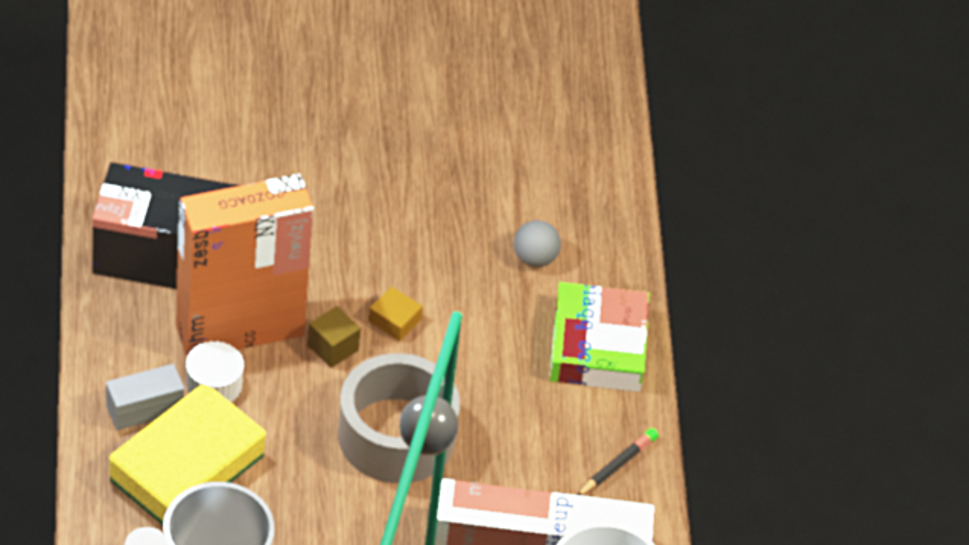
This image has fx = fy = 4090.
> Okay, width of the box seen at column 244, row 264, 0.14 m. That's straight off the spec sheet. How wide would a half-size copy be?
0.07 m.
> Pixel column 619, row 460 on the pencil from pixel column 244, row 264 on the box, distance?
0.44 m.
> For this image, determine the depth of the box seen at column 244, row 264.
4.23 m.
